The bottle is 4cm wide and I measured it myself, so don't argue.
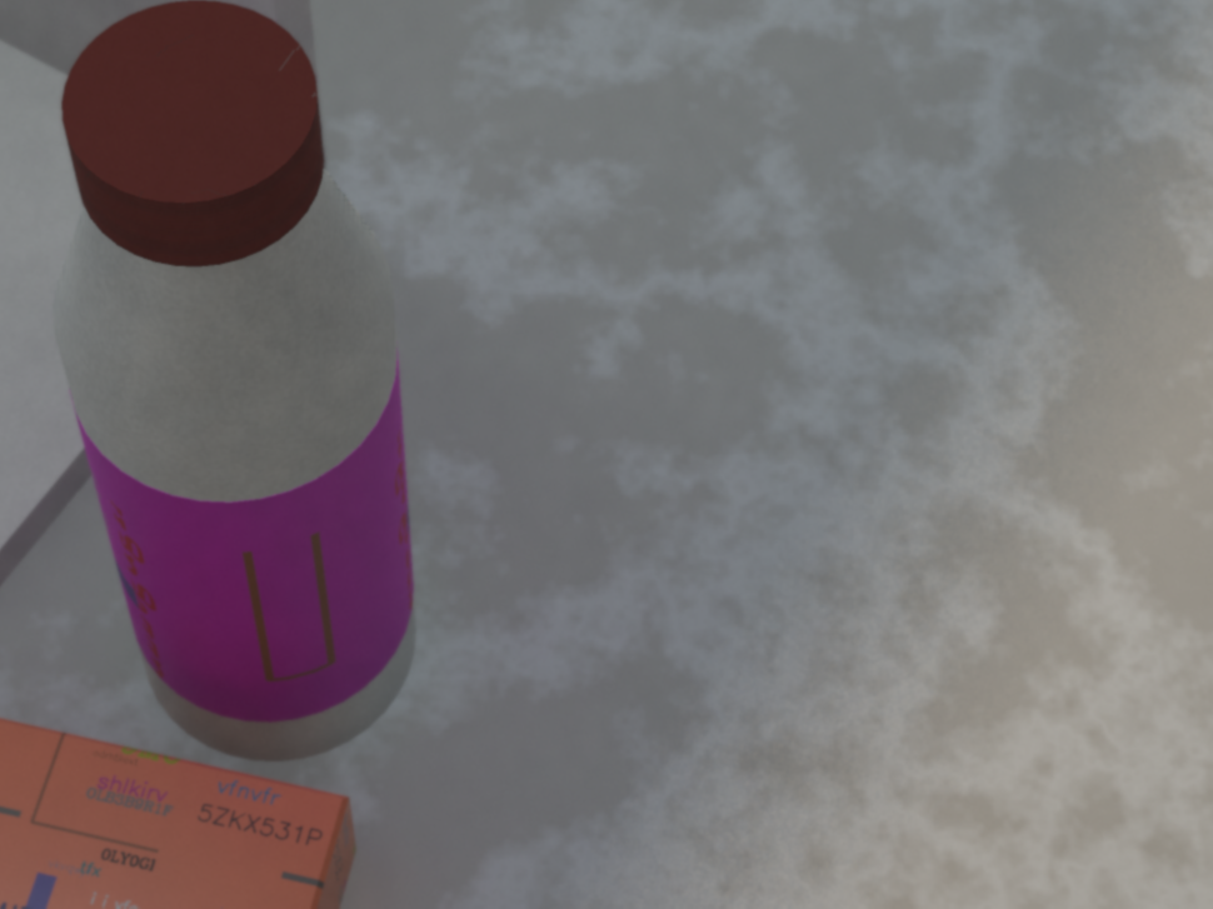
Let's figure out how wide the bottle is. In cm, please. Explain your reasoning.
Real span ≈ 4.0 cm (as stated)
No estimate is needed, so the answer is 4.0 cm.
